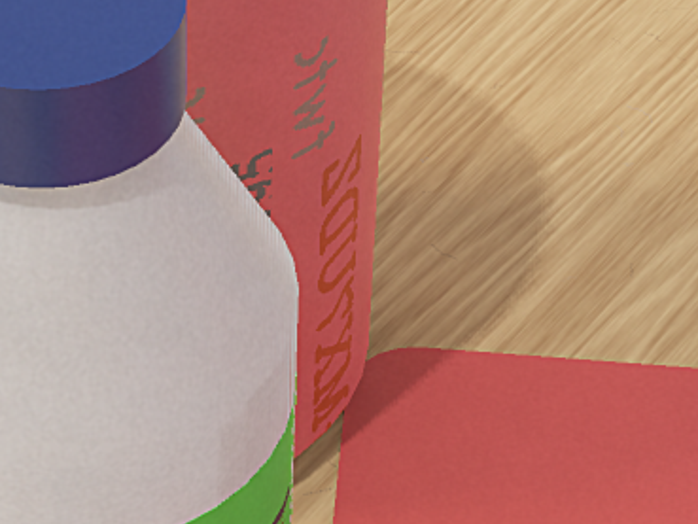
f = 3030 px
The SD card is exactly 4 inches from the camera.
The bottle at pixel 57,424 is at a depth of 13 inches.
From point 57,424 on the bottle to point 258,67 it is 3 inches.
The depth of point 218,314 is 13 inches.
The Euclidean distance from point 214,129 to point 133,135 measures 3 inches.
